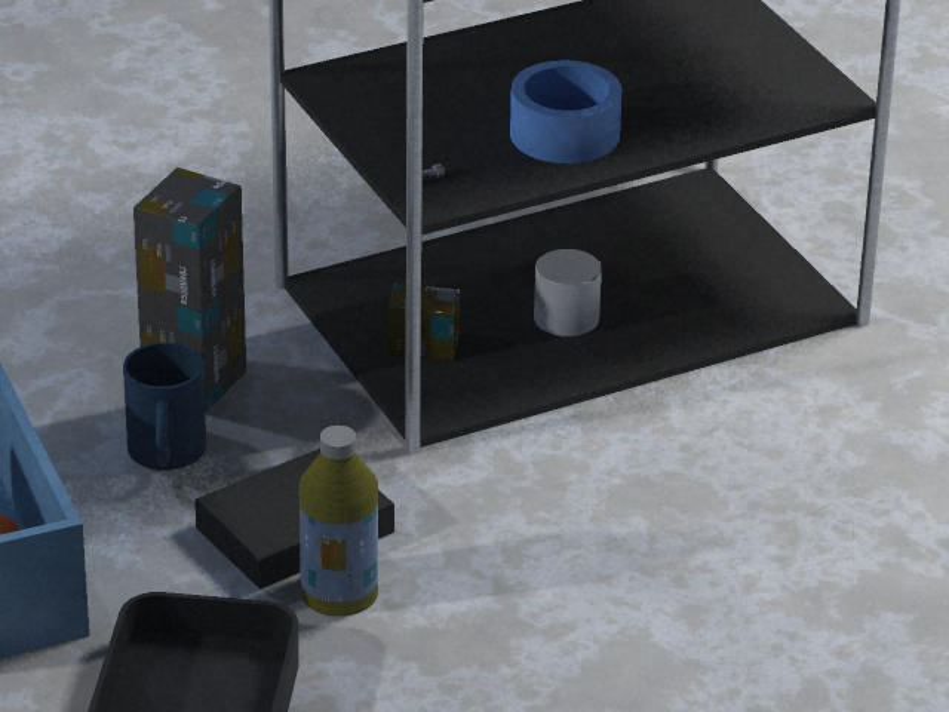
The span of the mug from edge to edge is 0.07 m.
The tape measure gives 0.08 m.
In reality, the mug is 0.08 m wide.
